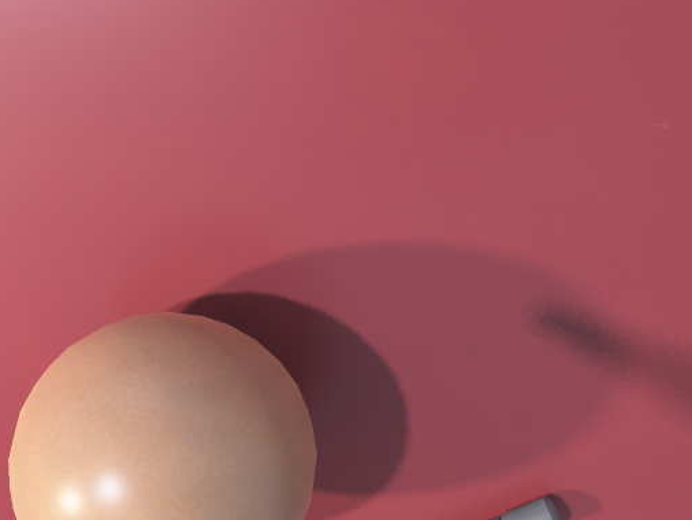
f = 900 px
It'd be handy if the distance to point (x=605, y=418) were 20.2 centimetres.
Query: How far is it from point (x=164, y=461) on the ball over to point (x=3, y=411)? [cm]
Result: They're about 8.9 centimetres apart.
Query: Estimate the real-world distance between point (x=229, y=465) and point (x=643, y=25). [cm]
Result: That's roughly 12.7 centimetres.
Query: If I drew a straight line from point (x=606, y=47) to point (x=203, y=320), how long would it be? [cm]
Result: Estimated: 10.6 centimetres.
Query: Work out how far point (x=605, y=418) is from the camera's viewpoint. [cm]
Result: 22.9 centimetres or so.
